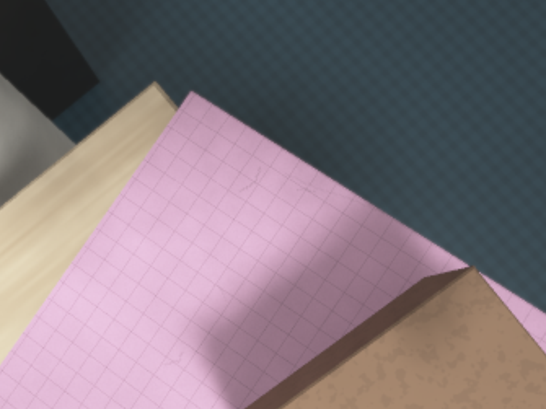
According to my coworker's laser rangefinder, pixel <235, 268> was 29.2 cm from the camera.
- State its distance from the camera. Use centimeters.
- 29.2 cm.
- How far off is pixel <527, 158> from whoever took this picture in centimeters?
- 110.4 cm.
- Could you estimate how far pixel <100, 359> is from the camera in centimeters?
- 28.3 cm.
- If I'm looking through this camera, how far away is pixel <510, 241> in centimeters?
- 107.9 cm.
